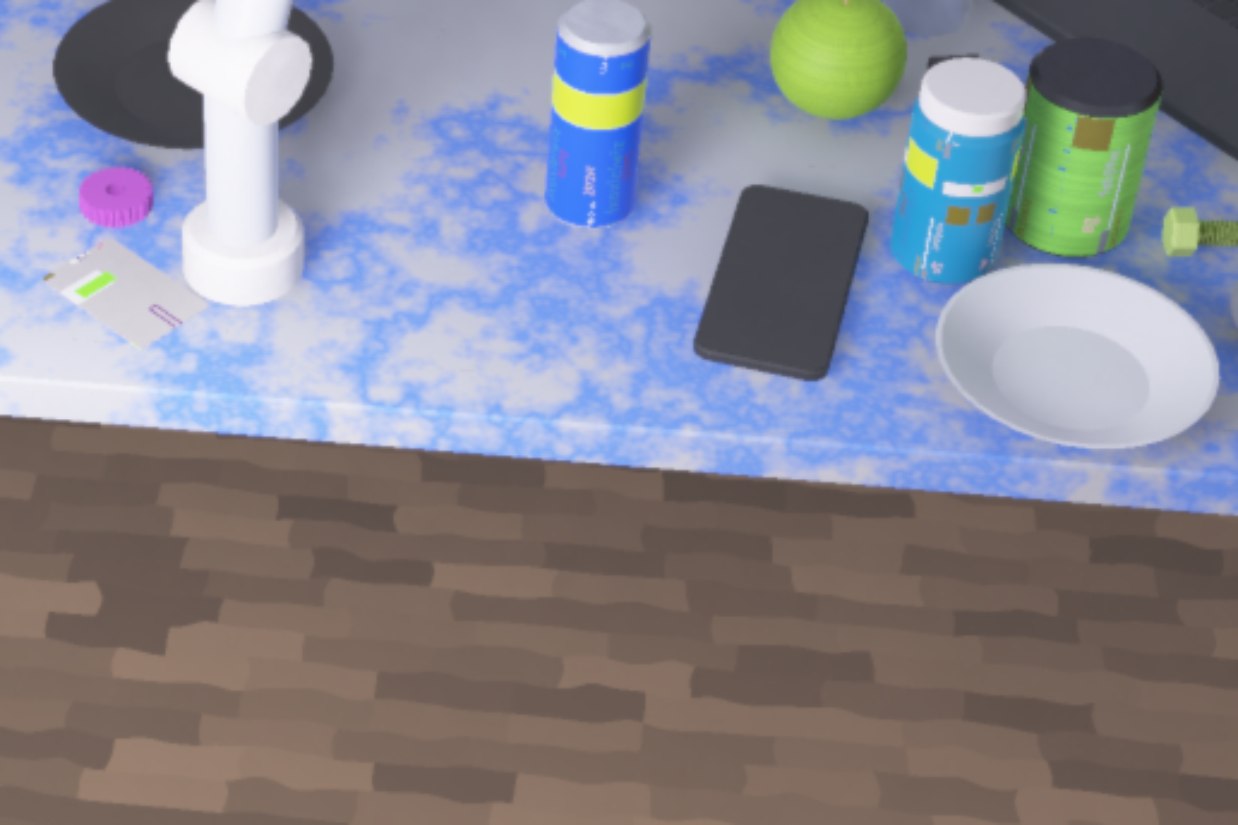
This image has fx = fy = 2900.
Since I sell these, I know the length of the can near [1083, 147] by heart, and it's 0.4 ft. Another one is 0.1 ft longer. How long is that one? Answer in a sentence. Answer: That would be 0.5 ft.
